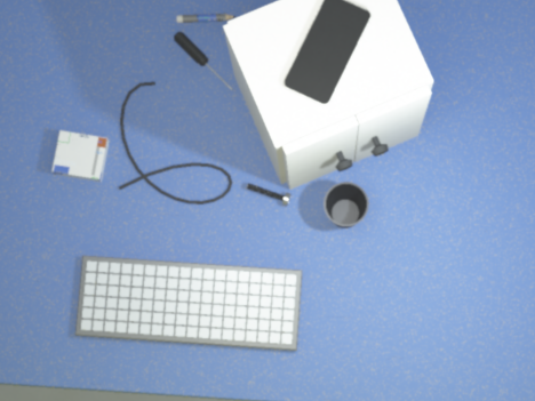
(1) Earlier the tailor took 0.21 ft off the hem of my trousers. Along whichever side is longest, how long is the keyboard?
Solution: 1.2 ft
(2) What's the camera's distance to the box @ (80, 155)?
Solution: 8 ft
